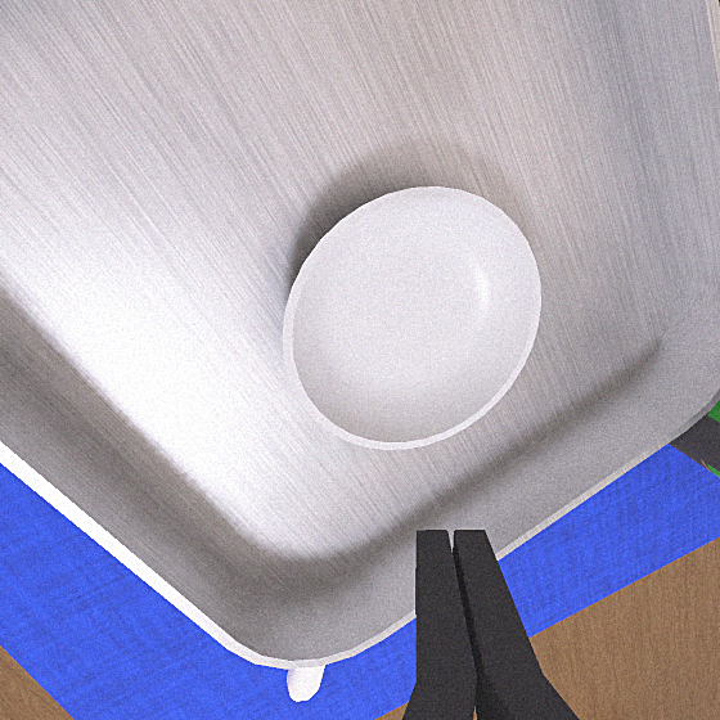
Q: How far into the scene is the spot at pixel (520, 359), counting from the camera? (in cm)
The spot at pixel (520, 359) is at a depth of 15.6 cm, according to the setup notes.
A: 15.6 cm.
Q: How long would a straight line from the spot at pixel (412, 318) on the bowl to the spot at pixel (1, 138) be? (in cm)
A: 10.1 cm.
